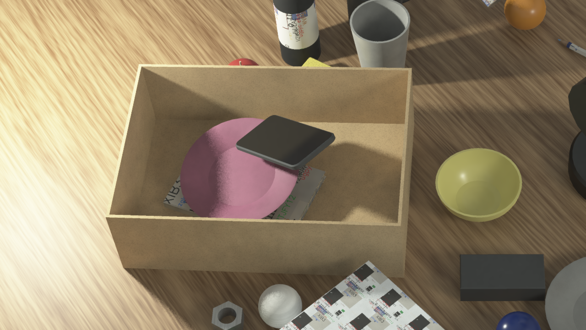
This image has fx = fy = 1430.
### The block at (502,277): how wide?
roughly 0.06 m

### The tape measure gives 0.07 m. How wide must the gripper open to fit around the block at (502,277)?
0.07 m

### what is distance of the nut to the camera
roughly 2.19 m

